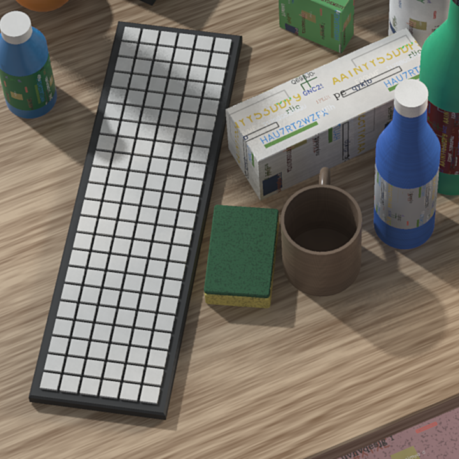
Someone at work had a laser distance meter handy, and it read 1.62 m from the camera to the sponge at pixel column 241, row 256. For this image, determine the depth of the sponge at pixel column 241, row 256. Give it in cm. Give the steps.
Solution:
Depth = 162.0 cm, as given
Answer: 162.0 cm
